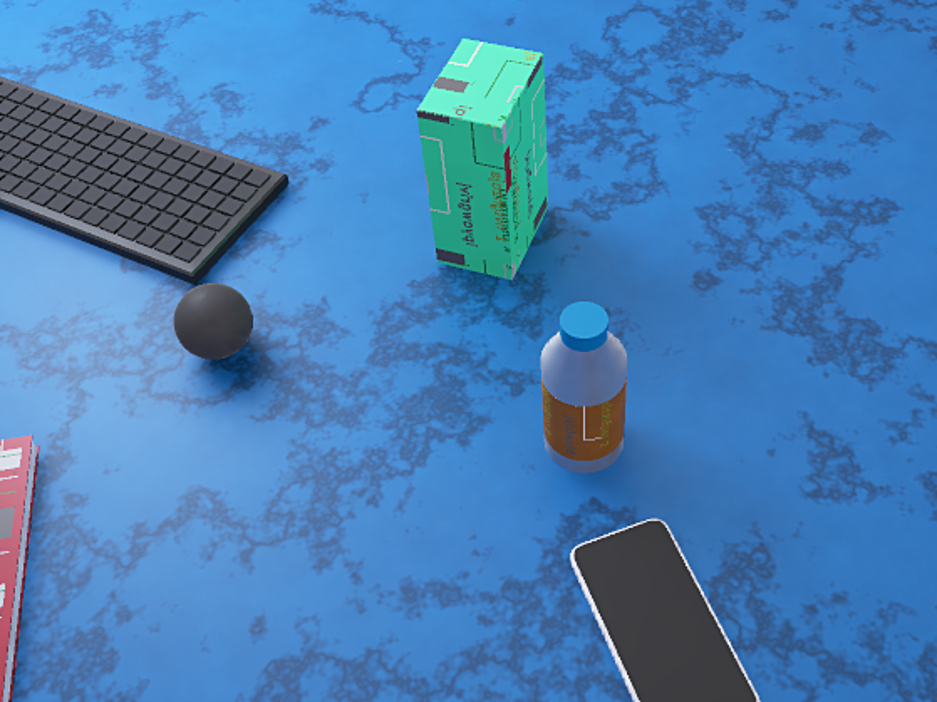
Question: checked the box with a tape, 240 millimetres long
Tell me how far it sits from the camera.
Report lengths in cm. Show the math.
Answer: Physical size = 24.0 cm (your figure)
Endpoints: (479, 42), (486, 273)
Size in the image = √((486 - 479)² + (273 - 42)²) = 231 px
Focal length ≈ 1160 px
Depth = focal length × physical size / size in the image = 1160 × 24.0 / 231 = 120.5 cm
